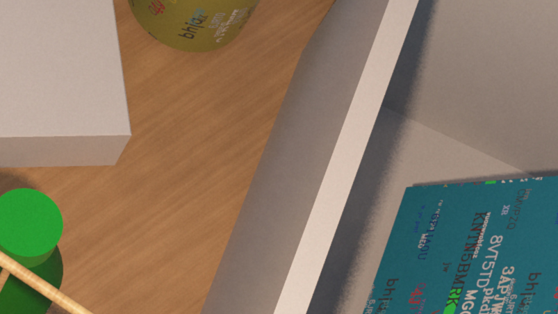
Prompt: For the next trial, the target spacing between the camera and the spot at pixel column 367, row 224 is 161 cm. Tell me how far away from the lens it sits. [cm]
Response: 110.6

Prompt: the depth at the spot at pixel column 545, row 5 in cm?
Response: 101.8

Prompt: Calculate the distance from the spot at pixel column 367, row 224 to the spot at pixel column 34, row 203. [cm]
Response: 26.6

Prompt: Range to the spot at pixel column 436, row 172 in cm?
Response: 113

